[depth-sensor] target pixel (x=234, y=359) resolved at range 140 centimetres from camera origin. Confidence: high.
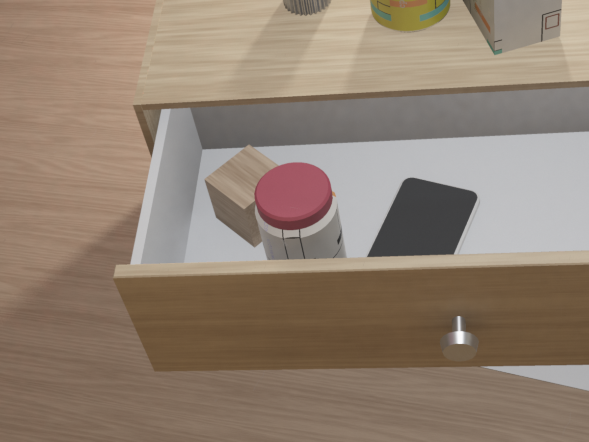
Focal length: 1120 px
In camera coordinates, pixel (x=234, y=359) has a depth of 140 centimetres.
